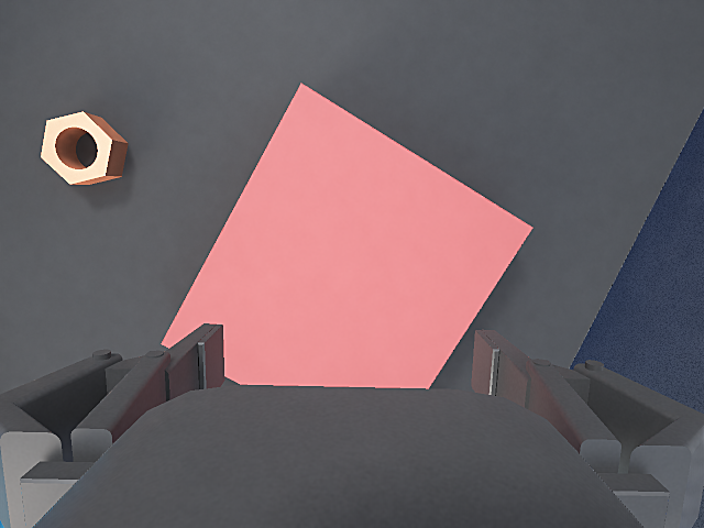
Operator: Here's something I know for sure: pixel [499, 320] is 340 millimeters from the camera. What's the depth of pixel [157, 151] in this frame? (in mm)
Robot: 304
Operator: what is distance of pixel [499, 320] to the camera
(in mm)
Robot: 340
